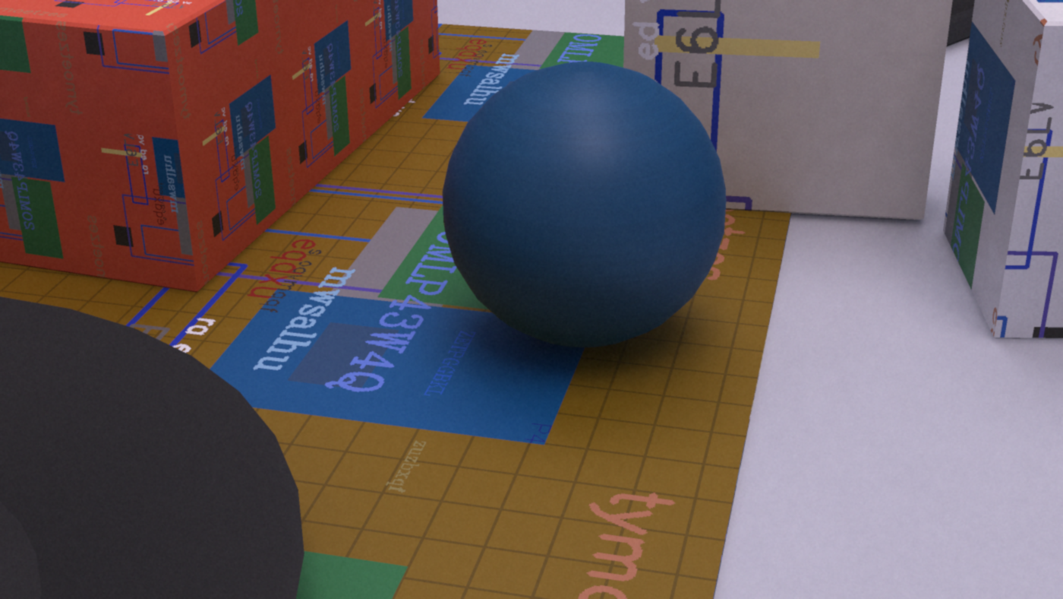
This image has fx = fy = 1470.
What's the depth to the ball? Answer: 31.3 cm
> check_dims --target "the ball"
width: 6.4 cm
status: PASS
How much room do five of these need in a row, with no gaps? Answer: 32 cm
